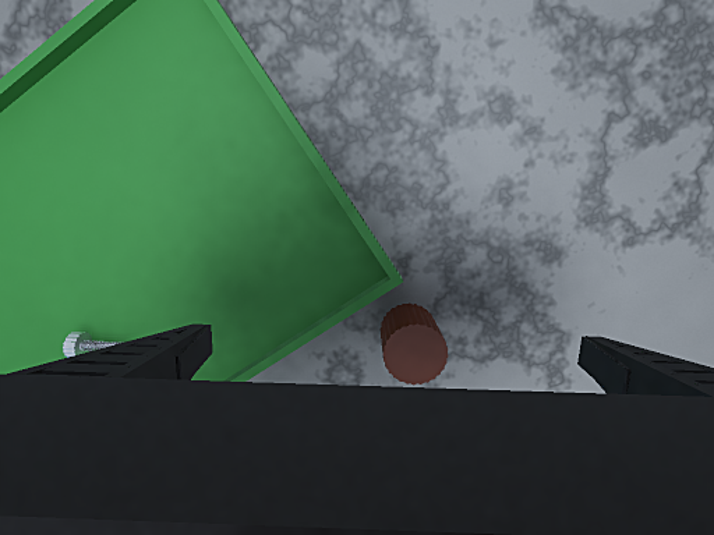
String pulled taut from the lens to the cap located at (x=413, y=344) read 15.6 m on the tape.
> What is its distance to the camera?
That 15.6 m doesn't fit this picture. I'd estimate 15.6 centimeters.
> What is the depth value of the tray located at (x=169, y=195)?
17 centimeters or so.
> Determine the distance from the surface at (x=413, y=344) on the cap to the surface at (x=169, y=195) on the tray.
Somewhere around 11.8 centimeters.
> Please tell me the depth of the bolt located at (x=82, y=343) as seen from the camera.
About 17.6 centimeters from the camera.
